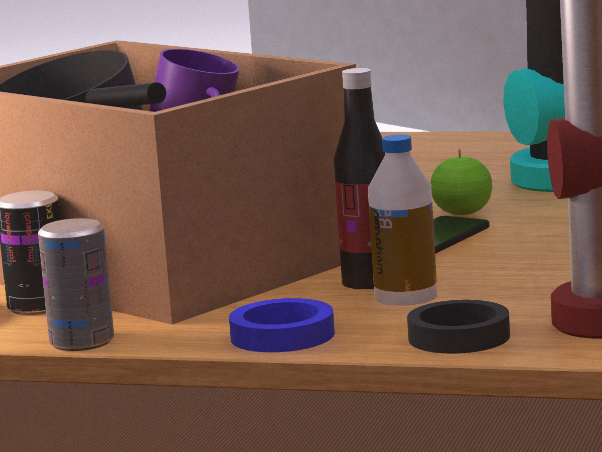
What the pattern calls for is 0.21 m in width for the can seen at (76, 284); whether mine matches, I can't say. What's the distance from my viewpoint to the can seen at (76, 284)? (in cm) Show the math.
Physical size ≈ 6.5 cm
Opposite edges: (43, 287), (108, 281)
Size in pixels = √((108 − 43)² + (287 − 281)²) = 65 px
Focal length ≈ 2150 px
Depth = focal length × physical size / size in pixels = 2150 × 6.5 / 65 = 215.0 cm
